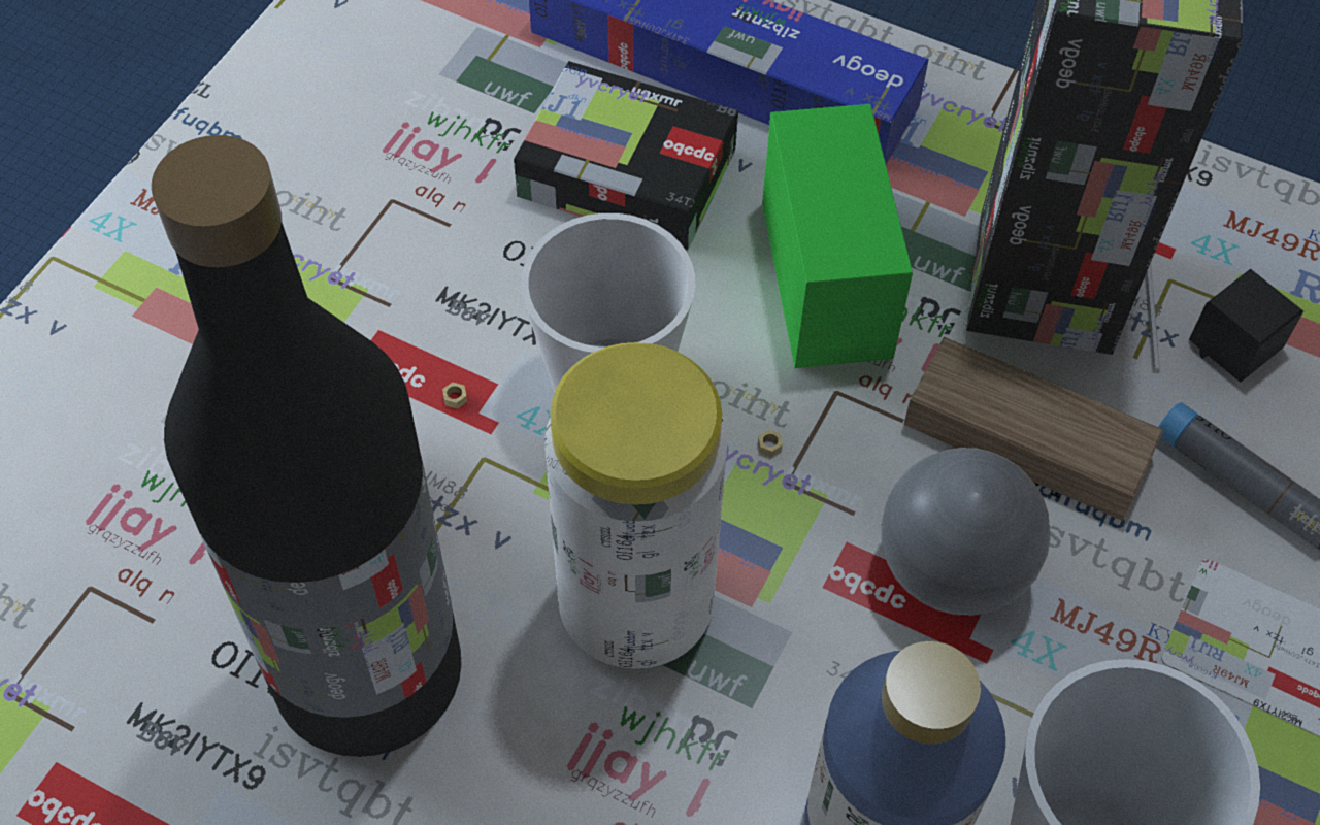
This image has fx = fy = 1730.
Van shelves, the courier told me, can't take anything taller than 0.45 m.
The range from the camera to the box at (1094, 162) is 0.68 m.
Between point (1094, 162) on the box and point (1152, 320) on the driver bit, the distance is 0.13 m.
